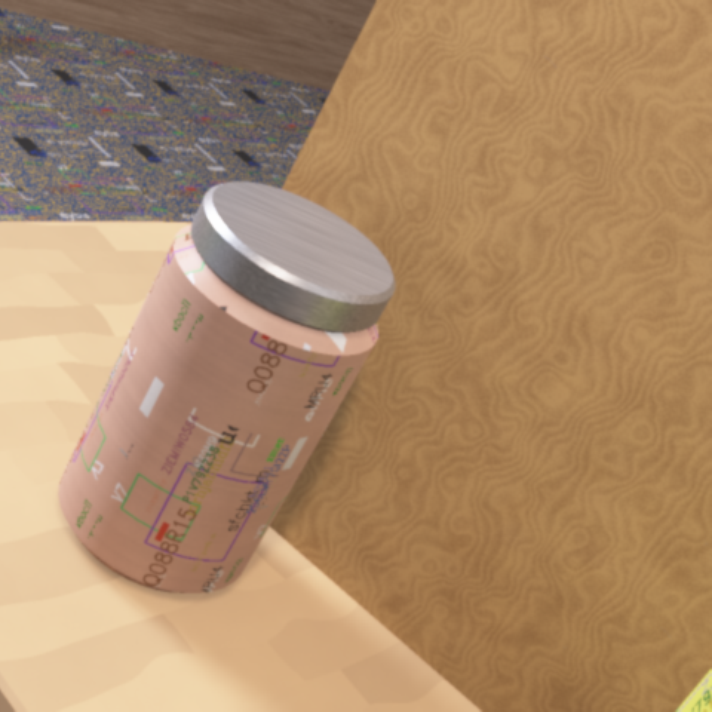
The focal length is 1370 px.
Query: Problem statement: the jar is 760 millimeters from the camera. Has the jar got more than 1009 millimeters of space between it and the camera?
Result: No
